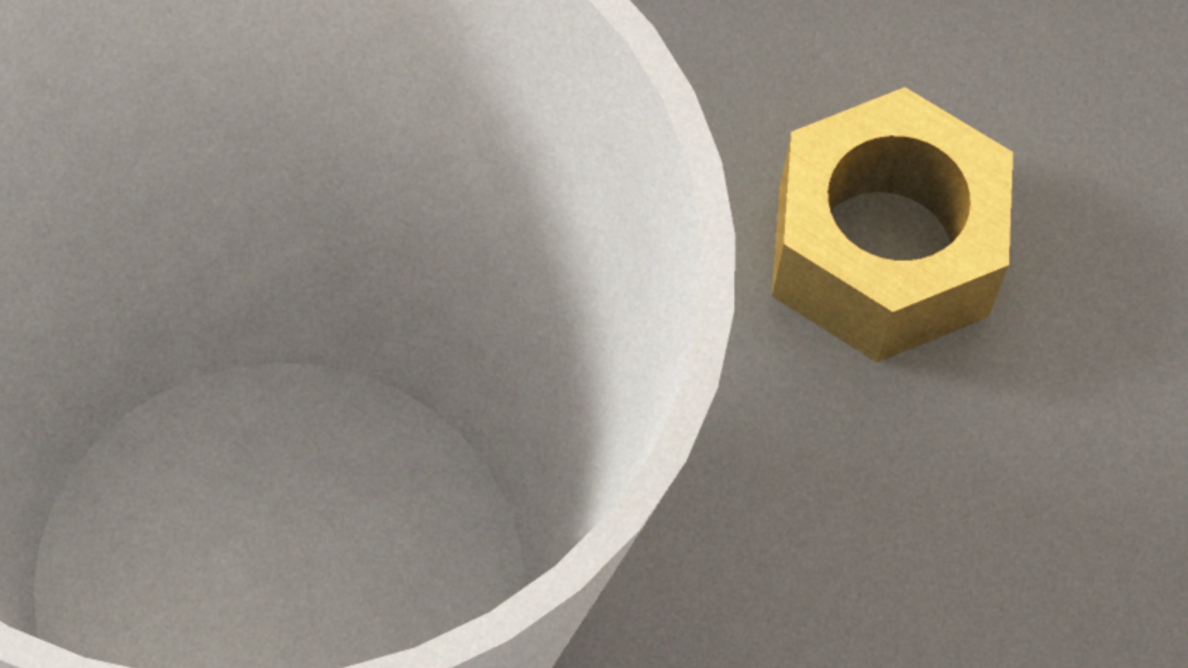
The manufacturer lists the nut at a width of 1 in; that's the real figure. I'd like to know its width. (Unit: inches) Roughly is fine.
1
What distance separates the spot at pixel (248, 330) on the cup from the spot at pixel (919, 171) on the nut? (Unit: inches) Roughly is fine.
3
